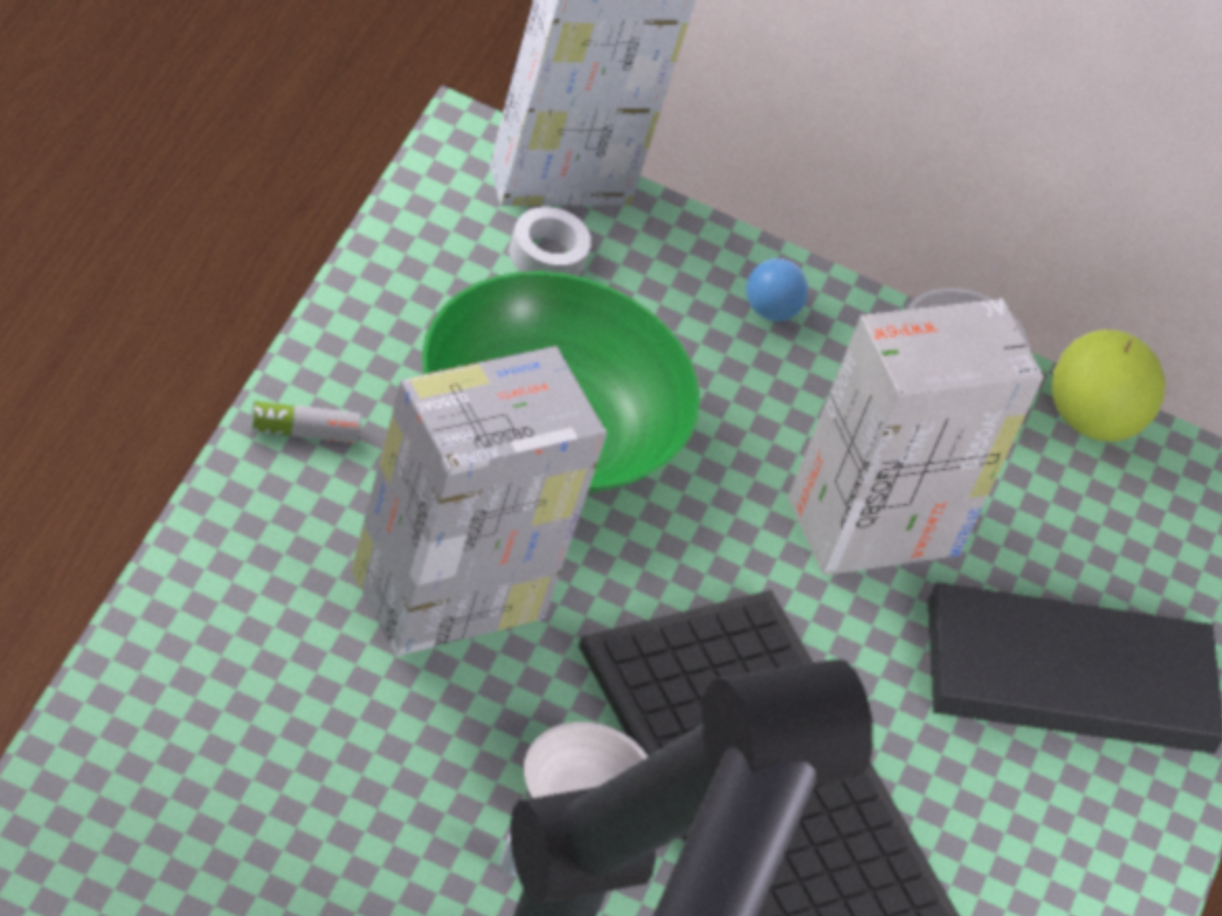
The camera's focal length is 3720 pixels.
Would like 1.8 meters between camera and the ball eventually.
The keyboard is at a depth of 2.14 meters.
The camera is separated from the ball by 2.37 meters.
